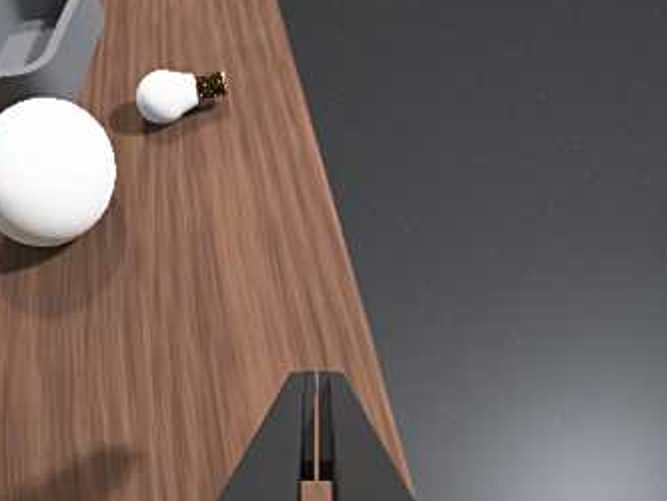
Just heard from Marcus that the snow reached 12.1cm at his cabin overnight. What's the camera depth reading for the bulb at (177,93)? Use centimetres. 24.3 centimetres
